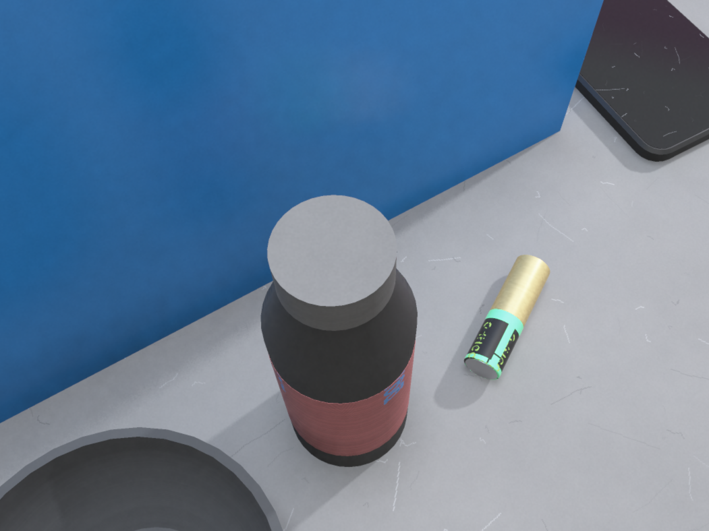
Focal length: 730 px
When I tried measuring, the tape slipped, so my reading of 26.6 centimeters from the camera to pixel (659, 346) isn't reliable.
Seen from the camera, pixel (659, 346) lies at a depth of 27.7 centimeters.
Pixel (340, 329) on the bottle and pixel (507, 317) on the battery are 11.4 centimeters apart.
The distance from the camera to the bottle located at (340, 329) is 17.2 centimeters.
